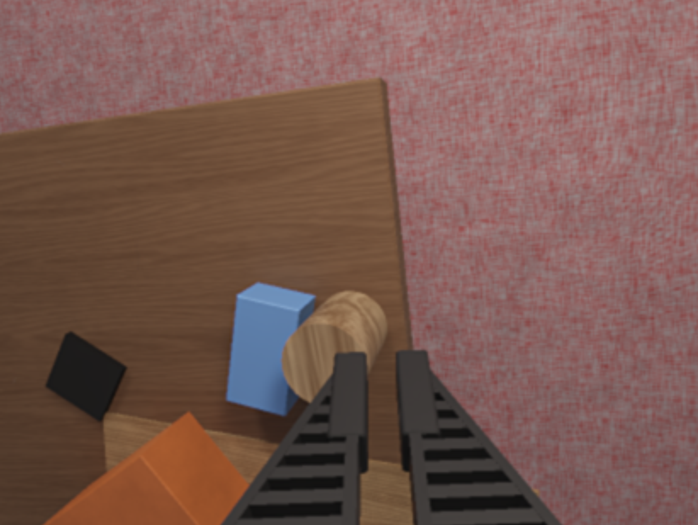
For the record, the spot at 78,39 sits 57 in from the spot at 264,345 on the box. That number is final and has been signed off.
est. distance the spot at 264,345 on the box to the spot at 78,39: 57 in
